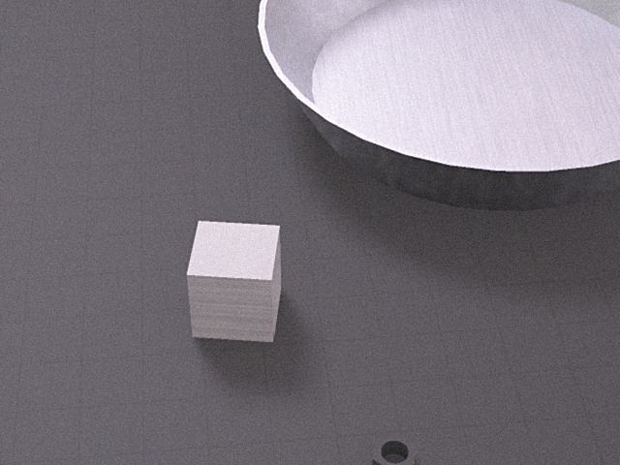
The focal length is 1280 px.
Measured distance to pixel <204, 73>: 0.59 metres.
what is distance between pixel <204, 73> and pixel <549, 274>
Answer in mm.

193

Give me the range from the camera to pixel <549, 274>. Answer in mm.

493

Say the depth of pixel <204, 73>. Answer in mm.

590

